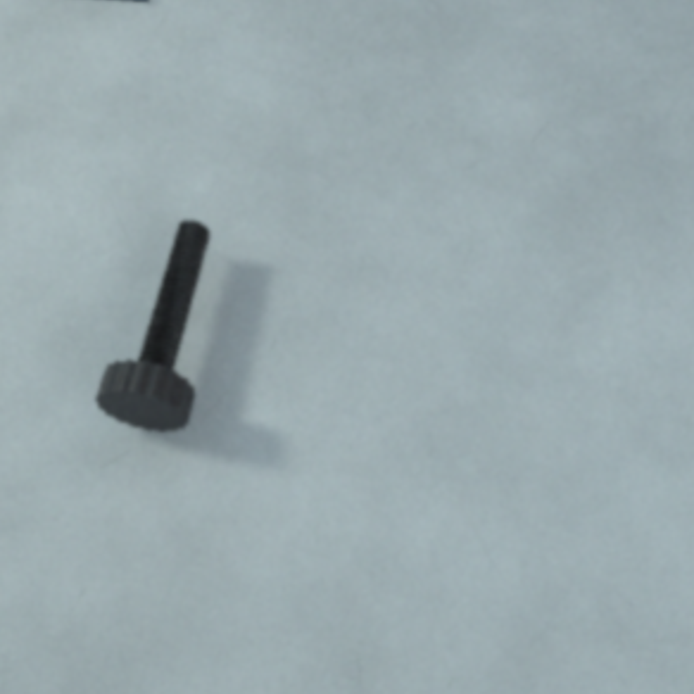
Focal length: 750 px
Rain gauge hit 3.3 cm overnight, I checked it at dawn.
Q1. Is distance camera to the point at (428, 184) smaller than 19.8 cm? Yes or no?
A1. No

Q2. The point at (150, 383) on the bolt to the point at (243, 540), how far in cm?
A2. ~5.6 cm

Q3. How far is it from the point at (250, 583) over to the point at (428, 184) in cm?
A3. It comes to 17 cm.

